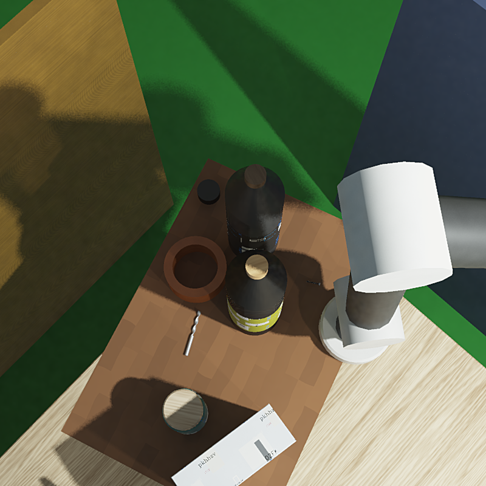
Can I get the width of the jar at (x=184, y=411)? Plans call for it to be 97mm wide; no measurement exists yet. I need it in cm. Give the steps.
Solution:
Depth ≈ 117.0 cm
Edges: (164, 401), (206, 421)
Size in the image = sqrt((206 - 164)^2 + (421 - 401)^2) = 47 px
Focal length ≈ 770 px
Real size = depth * size in the image / focal length = 117.0 * 47 / 770 = 7.1 cm
